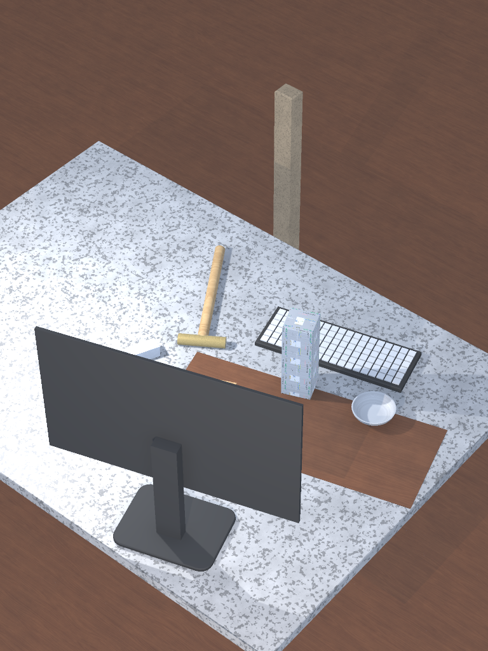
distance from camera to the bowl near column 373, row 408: 3.71 metres
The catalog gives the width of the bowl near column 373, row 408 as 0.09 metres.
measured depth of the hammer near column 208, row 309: 3.71 metres
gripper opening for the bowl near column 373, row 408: 0.09 metres
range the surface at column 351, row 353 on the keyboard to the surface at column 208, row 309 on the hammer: 0.34 metres
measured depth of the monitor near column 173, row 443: 3.11 metres
